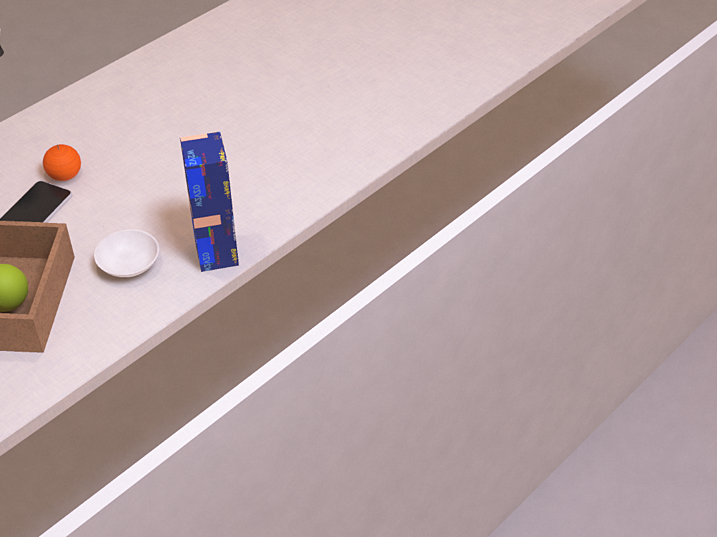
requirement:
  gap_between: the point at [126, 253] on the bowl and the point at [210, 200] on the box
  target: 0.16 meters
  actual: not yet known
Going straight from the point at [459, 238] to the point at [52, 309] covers 0.64 meters.
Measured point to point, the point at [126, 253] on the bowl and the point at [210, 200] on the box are 0.21 meters apart.
